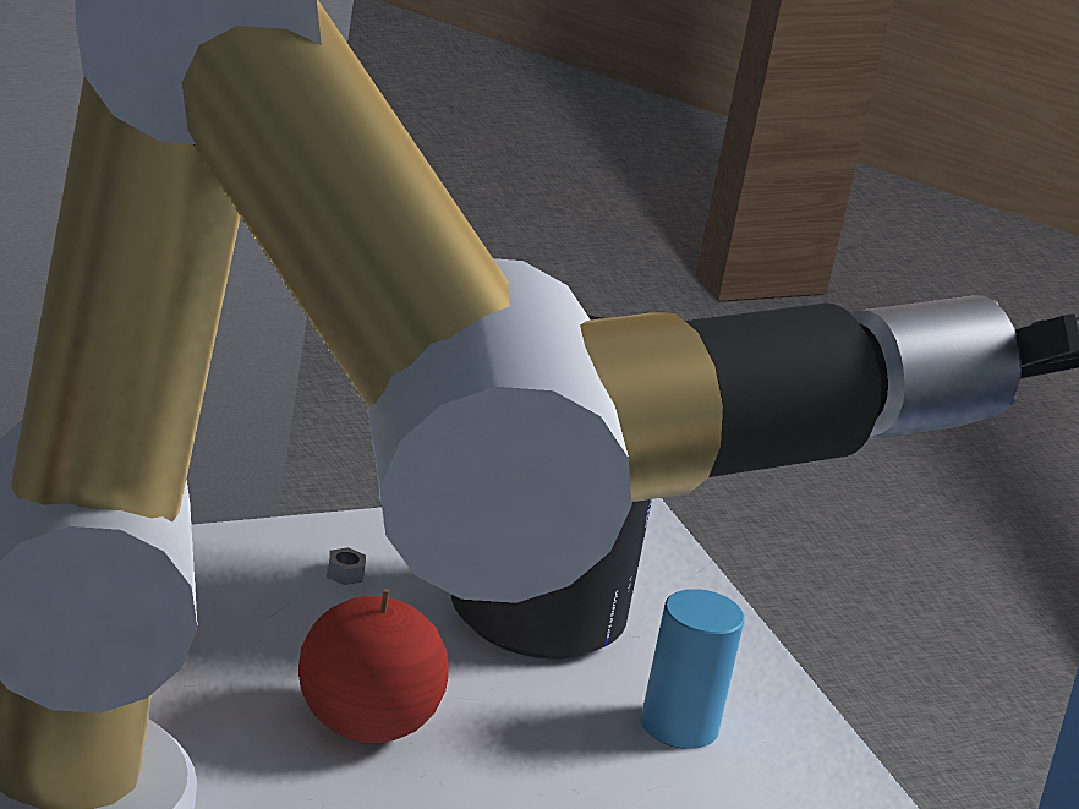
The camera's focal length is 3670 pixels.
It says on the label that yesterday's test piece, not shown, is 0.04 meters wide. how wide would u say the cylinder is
About 0.03 meters.
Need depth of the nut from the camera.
1.61 meters or so.
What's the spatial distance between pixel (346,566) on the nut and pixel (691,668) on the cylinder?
roughly 0.18 meters
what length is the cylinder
around 0.07 meters
